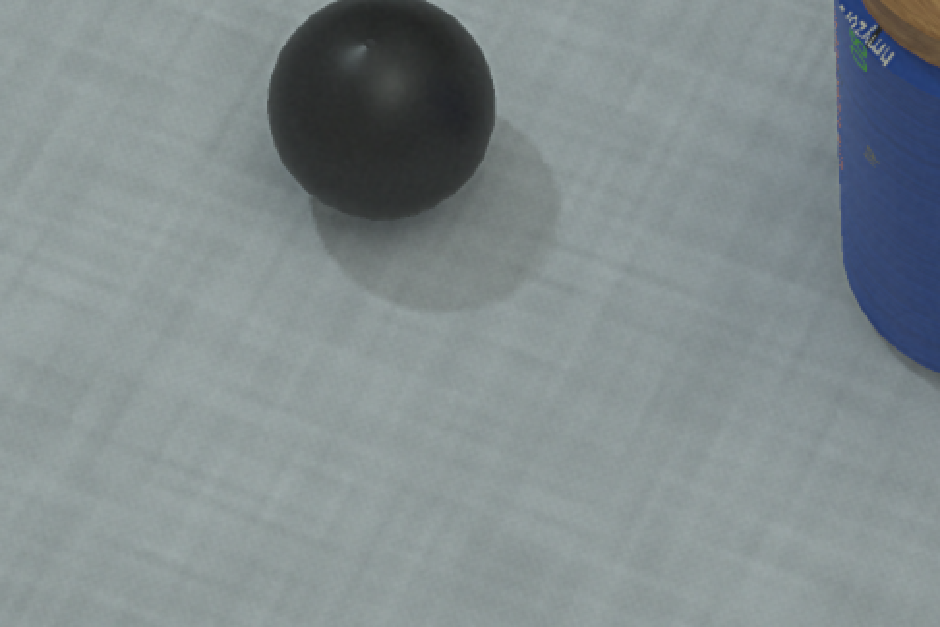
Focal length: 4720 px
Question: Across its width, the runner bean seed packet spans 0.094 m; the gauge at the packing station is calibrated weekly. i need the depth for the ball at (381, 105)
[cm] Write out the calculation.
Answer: True span ≈ 5.5 cm
Edges: (301, 25), (461, 185)
Apparent span = √((461 − 301)² + (185 − 25)²) = 226 px
Distance = focal length × true span ÷ apparent span = 4720 × 5.5 ÷ 226 = 114.9 cm
